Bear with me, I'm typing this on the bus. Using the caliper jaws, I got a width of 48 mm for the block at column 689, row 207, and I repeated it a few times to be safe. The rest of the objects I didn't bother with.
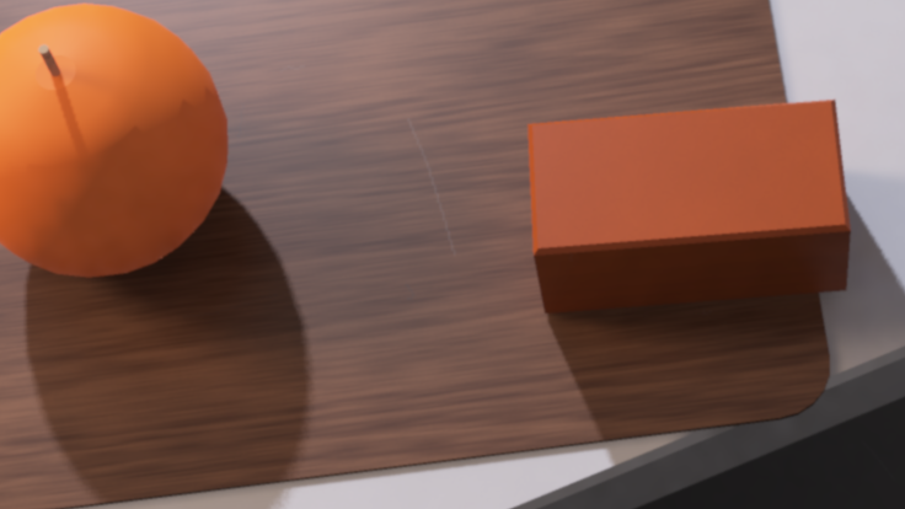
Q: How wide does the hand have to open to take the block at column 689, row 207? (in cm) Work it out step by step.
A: Real span = 4.8 cm (given)
Answer: 4.8 cm
